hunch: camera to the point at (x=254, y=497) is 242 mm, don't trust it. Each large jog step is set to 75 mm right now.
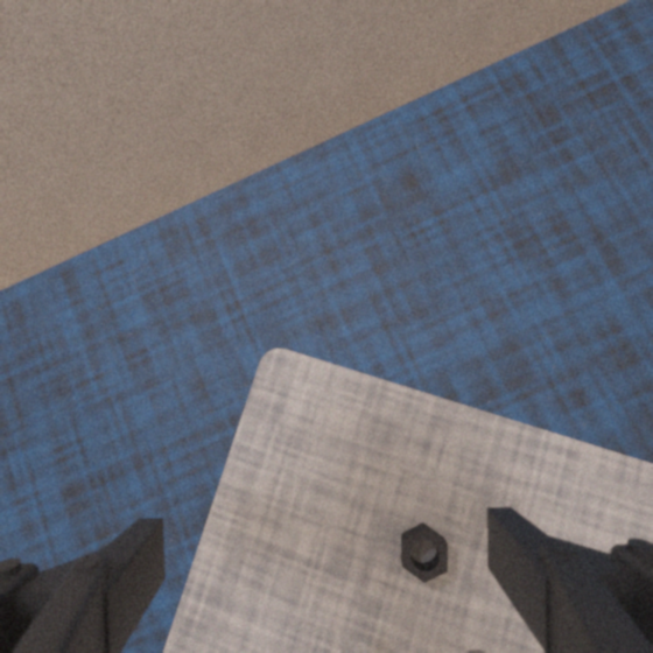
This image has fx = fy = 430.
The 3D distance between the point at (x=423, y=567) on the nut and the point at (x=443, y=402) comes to 73 mm.
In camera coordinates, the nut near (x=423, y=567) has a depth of 190 mm.
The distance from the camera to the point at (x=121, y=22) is 435 mm.
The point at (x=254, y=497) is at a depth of 208 mm.
